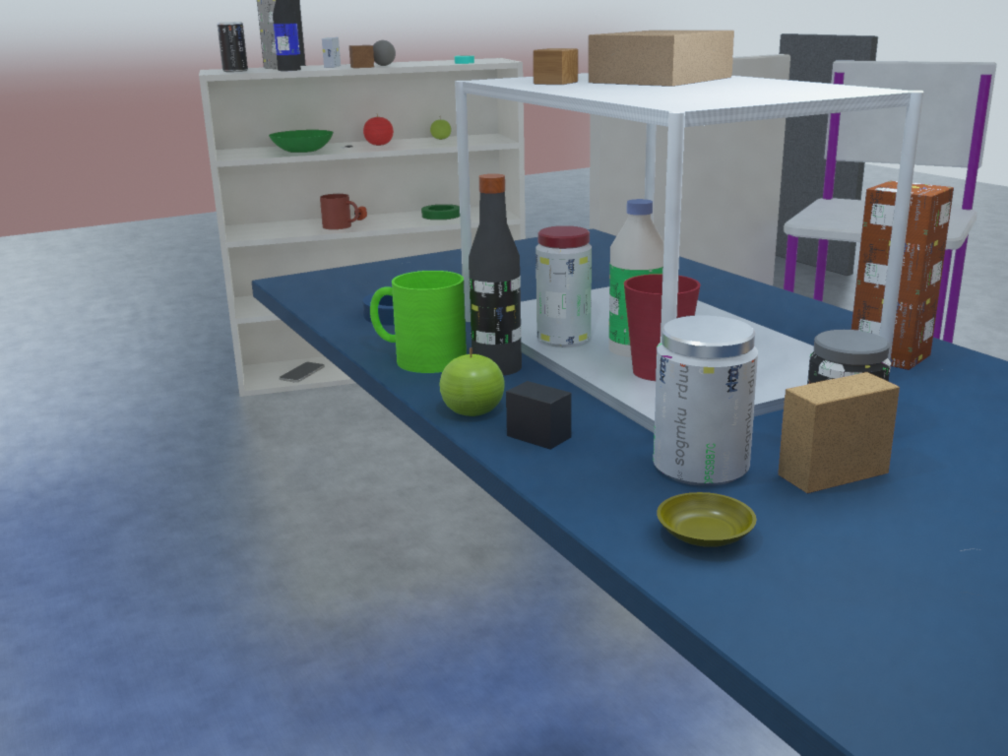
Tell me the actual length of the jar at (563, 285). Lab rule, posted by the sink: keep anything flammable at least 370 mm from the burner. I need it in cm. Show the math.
Distance ≈ 120.7 cm
Endpoints: (563, 225), (563, 346)
Span in the image = 346 - 225 = 121 px
Focal length ≈ 990 px
Actual span = distance * span in the image / focal length = 120.7 * 121 / 990 = 14.8 cm
